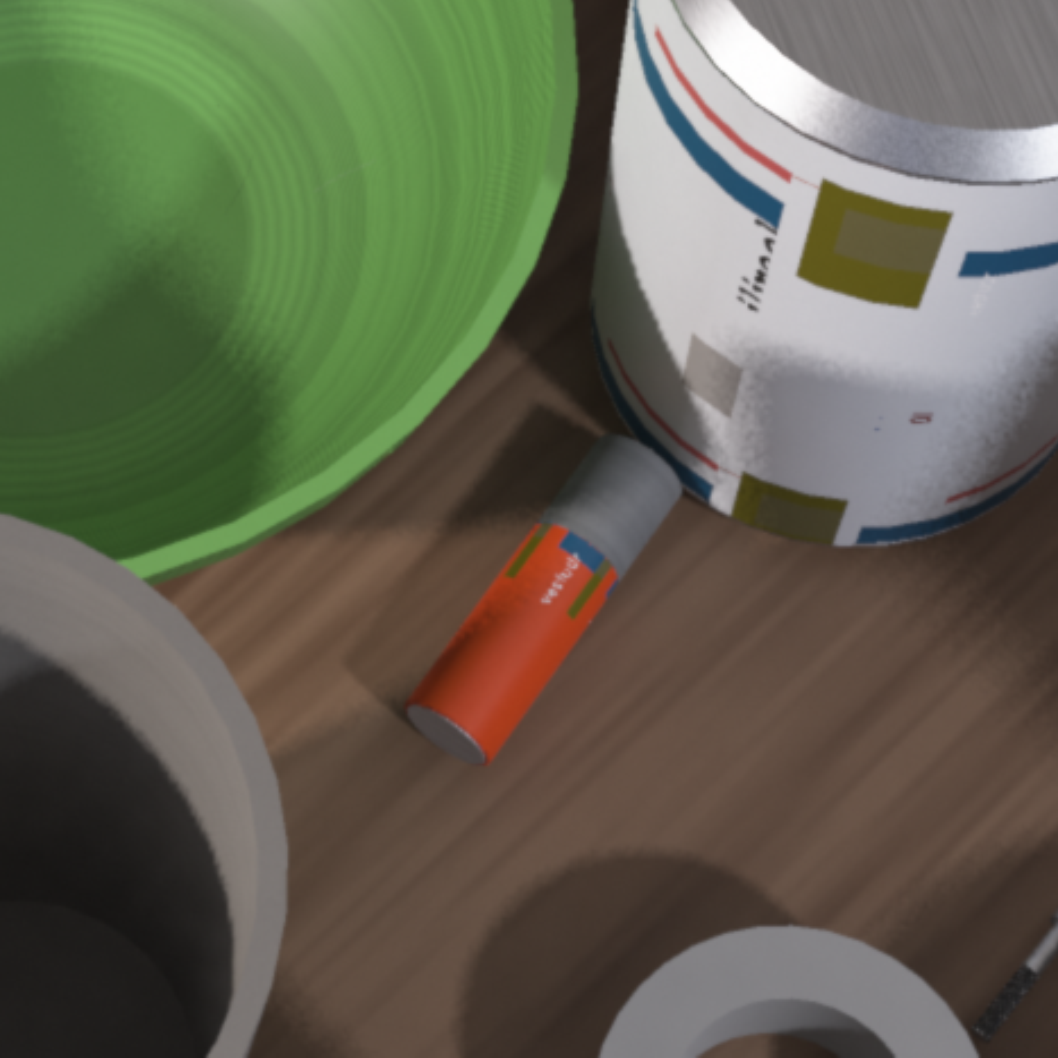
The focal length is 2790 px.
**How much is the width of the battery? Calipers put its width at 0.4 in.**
0.4 in wide.

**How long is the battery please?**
It's 1.5 in long.

